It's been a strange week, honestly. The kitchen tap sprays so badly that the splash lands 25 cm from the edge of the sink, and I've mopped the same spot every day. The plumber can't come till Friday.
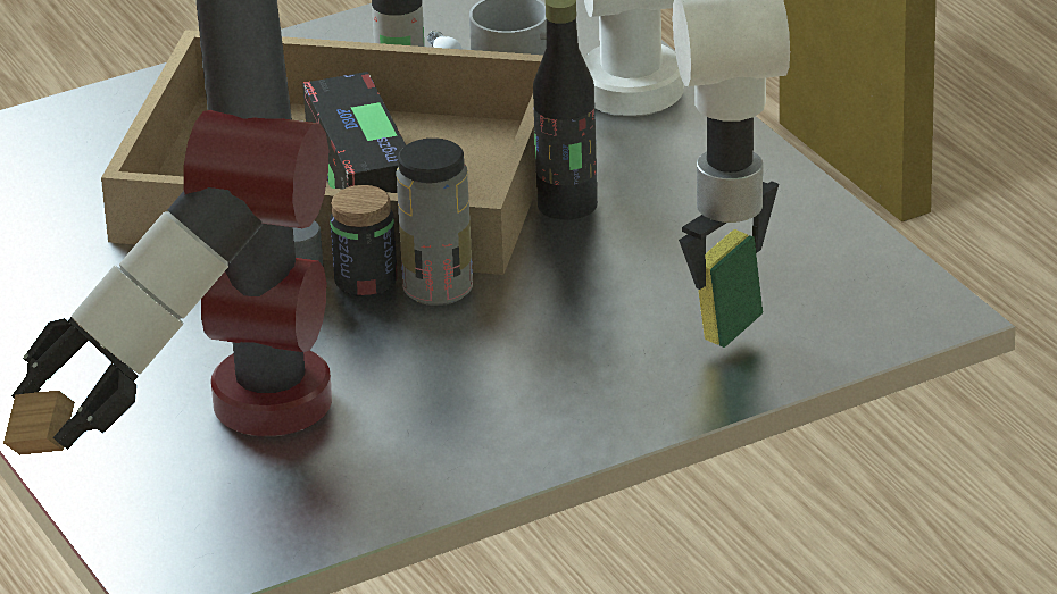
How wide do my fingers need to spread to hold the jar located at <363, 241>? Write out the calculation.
Depth ≈ 364.2 cm
Opposite edges: (332, 242), (395, 238)
Span in pixels = √((395 − 332)² + (242 − 238)²) = 63 px
Focal length ≈ 3820 px
Real span = depth × span in pixels / focal length = 364.2 × 63 / 3820 = 6.0 cm
